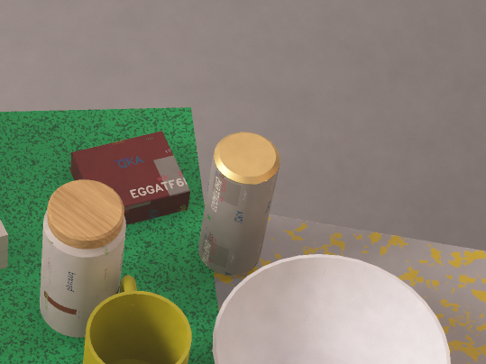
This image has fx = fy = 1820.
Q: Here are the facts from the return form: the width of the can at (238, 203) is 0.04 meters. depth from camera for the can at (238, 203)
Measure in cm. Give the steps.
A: True span = 4.0 cm (given)
Edge pixels: (206, 197), (269, 210)
Span in the image = sqrt((269 - 206)^2 + (210 - 197)^2) = 64 px
Depth = focal length * true span / span in the image = 1820 * 4.0 / 64 = 113.8 cm
